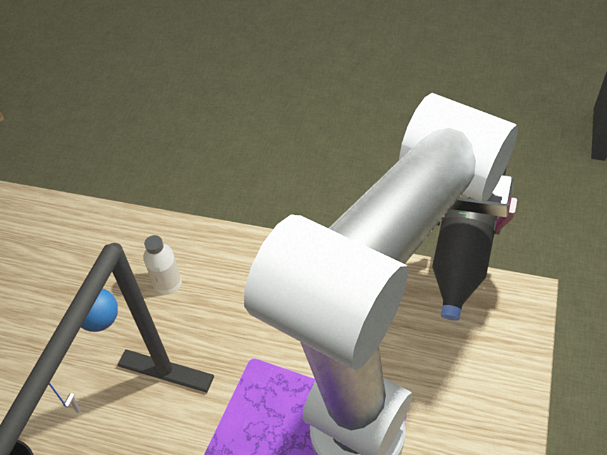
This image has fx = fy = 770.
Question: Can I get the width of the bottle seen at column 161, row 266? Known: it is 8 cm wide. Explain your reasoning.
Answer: True size = 8.0 cm (your figure)
So the width is 8.0 cm.
